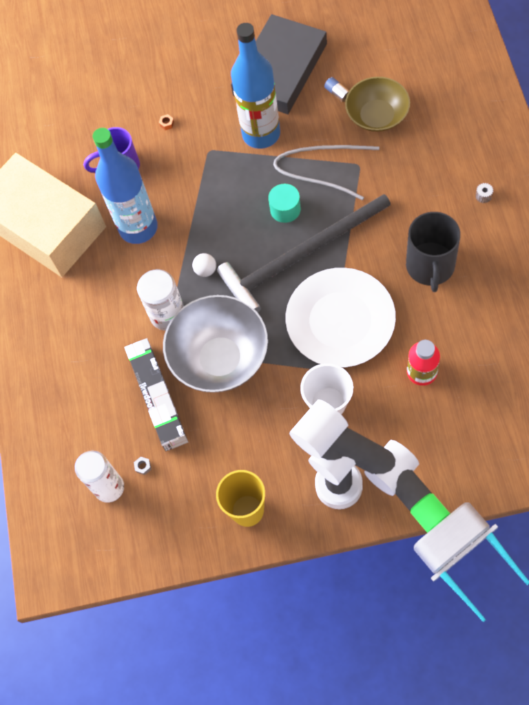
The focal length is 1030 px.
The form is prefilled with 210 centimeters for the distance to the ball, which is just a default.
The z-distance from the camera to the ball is 188 centimeters.
